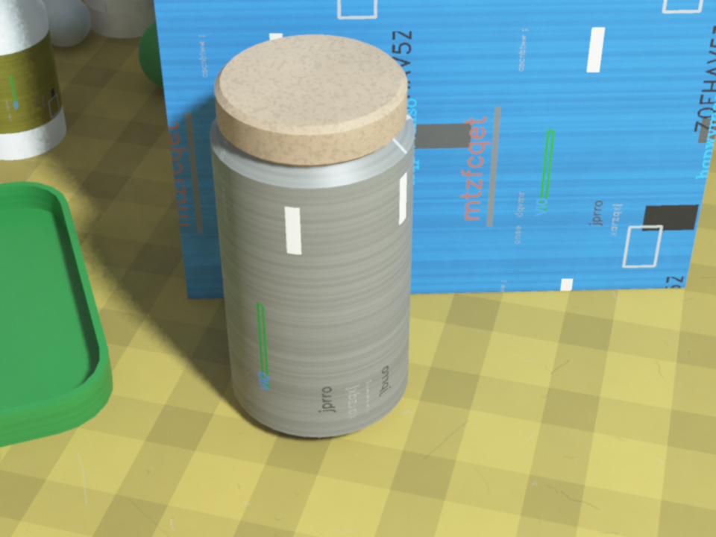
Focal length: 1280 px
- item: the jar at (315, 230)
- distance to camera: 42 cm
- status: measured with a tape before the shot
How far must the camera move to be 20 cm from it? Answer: 22 cm
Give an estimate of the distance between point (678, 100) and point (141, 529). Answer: 25.9 cm
